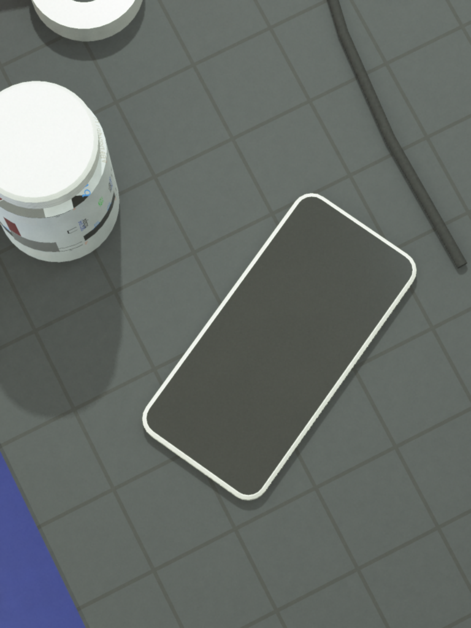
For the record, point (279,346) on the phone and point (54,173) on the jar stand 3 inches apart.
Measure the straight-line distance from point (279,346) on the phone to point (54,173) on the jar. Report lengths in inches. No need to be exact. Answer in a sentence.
Going straight from point (279,346) on the phone to point (54,173) on the jar covers 3 inches.

